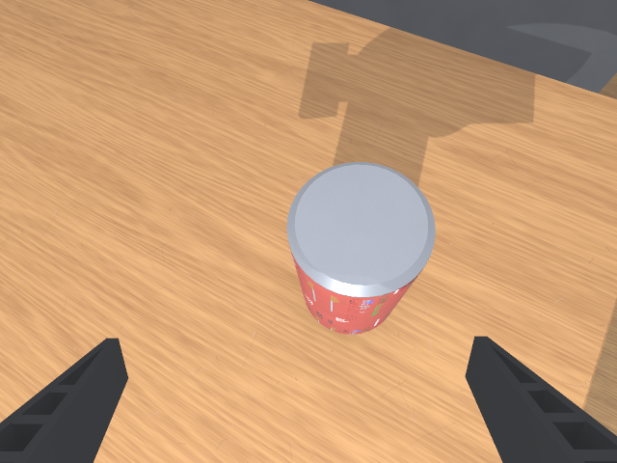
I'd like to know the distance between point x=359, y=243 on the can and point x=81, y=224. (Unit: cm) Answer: Approximately 25.9 cm.
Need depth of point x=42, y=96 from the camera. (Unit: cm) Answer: Approximately 37.5 cm.
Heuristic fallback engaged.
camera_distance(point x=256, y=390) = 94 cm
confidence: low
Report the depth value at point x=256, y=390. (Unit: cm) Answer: Approximately 26.3 cm.
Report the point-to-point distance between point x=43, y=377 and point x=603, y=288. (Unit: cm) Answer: Approximately 39.8 cm.
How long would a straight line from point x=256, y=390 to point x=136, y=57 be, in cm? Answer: Approximately 33.8 cm.
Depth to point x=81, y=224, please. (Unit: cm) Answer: Approximately 31.9 cm.
